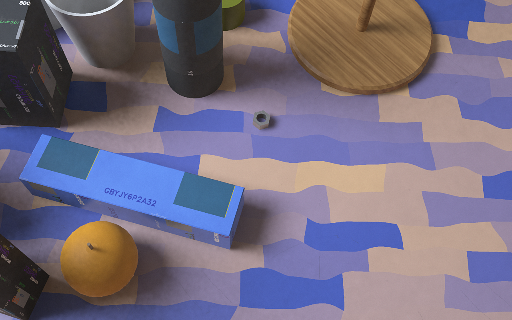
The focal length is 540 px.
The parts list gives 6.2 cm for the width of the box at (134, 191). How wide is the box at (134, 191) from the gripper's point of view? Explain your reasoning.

Physical span ≈ 6.2 cm (from the question)
No estimate is needed, so the answer is 6.2 cm.
